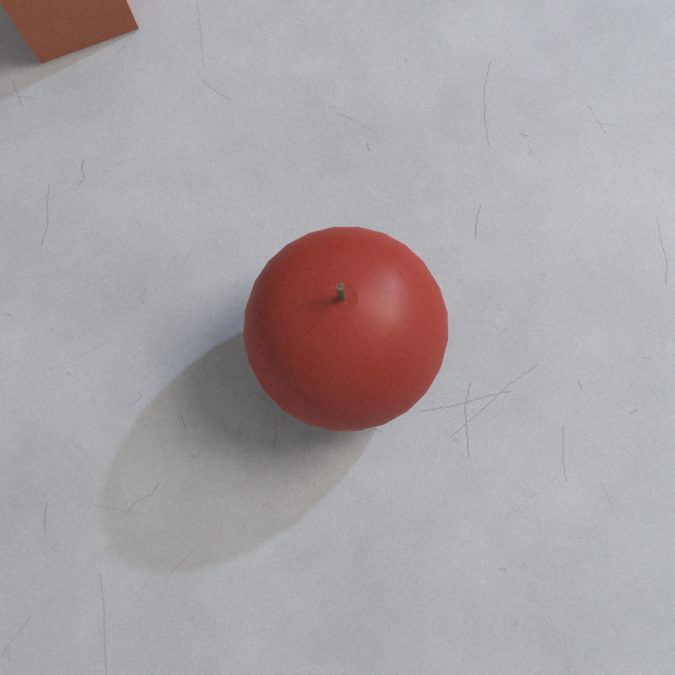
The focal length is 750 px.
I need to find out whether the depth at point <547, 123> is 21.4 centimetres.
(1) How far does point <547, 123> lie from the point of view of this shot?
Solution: approximately 31.5 centimetres
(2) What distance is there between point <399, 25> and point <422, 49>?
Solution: approximately 1.6 centimetres
